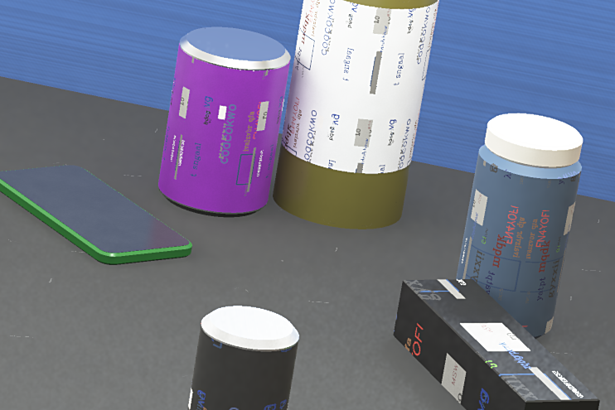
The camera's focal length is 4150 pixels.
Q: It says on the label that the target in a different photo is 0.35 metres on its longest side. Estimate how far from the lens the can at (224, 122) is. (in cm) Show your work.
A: True size ~ 12.6 cm
Edge pixels: (210, 215), (238, 29)
Apparent size = sqrt((238 - 210)**2 + (215 - 29)**2) = 188 px
Distance from the camera = focal length * true size / apparent size = 4150 * 12.6 / 188 = 278.1 cm
